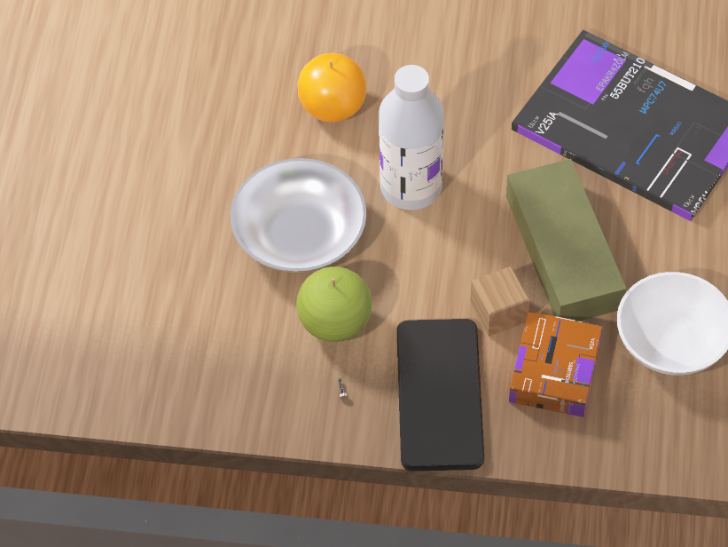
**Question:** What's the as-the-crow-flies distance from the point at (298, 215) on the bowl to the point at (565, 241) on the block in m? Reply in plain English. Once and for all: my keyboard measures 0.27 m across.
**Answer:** Measured in 3D, the distance from the point at (298, 215) on the bowl to the point at (565, 241) on the block is 0.25 m.

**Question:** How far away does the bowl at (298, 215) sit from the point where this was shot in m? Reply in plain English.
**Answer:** The camera is separated from the bowl at (298, 215) by 2.04 m.

